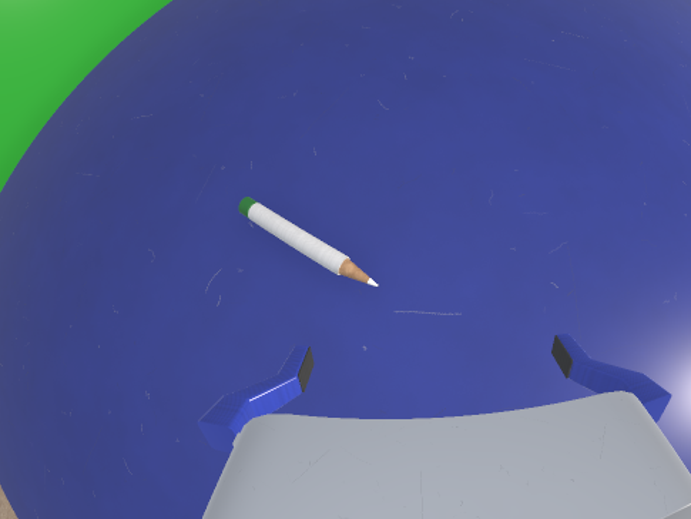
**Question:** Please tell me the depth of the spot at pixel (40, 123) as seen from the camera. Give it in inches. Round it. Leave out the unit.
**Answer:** 14

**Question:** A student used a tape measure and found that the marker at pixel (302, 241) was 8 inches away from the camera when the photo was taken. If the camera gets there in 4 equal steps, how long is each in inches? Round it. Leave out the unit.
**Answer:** 2

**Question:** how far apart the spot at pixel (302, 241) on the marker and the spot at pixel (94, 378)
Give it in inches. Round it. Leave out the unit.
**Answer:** 8

